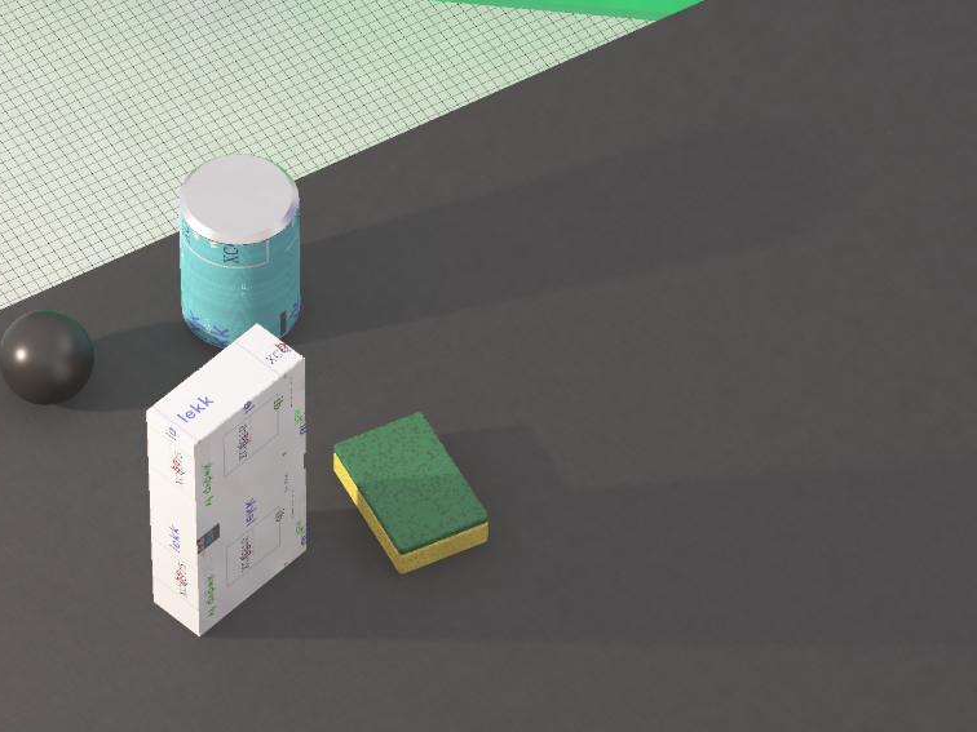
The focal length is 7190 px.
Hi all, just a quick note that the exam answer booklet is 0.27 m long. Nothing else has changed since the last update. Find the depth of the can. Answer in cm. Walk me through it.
Real size ≈ 11.6 cm
Opposite edges: (239, 154), (239, 337)
Size in the image = 337 - 154 = 183 px
Depth = focal length * real size / size in the image = 7190 * 11.6 / 183 = 455.8 cm
